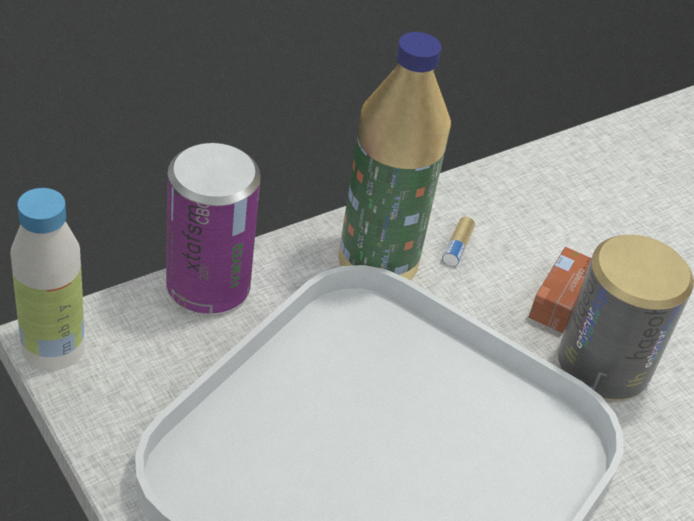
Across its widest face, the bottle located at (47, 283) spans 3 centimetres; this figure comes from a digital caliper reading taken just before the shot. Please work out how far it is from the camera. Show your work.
Real span ≈ 3.0 cm (your figure)
Edge pixels: (14, 281), (81, 276)
Span in pixels = √((81 − 14)² + (281 − 276)²) = 67 px
Focal length ≈ 1200 px
Depth = focal length × real span / span in pixels = 1200 × 3.0 / 67 = 53.7 cm
